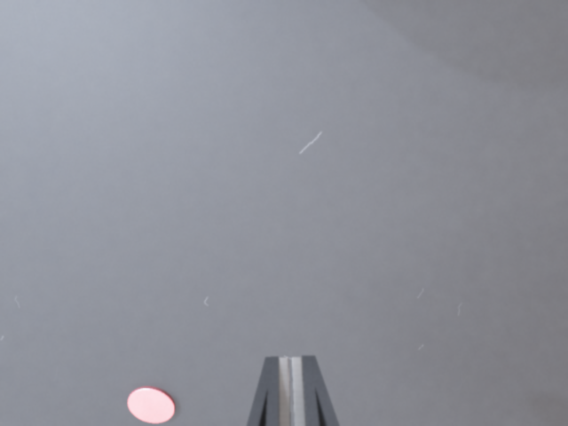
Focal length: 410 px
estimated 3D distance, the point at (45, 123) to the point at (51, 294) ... 7.6 centimetres
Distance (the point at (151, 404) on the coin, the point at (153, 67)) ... 15.6 centimetres
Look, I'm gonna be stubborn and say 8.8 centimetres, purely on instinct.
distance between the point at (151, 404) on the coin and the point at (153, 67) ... 15.6 centimetres
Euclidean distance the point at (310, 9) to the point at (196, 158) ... 6.3 centimetres
